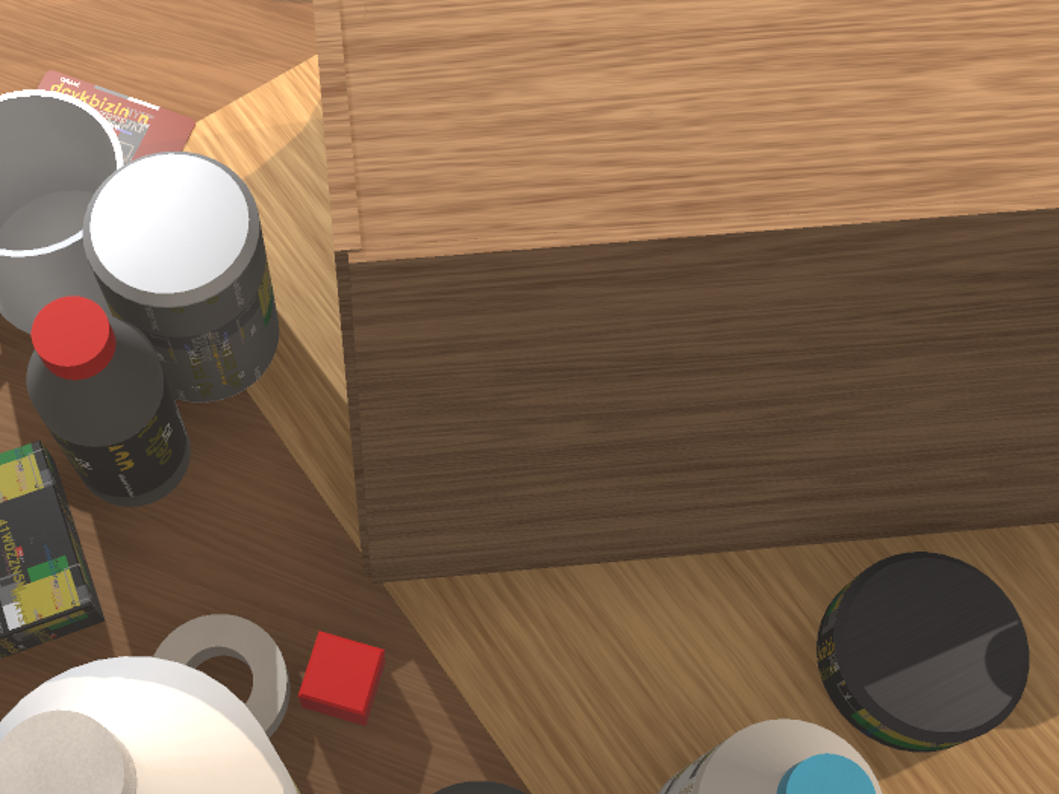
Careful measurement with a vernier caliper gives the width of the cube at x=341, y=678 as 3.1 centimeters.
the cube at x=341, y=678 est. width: 3.1 centimeters
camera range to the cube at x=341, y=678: 59.5 centimeters
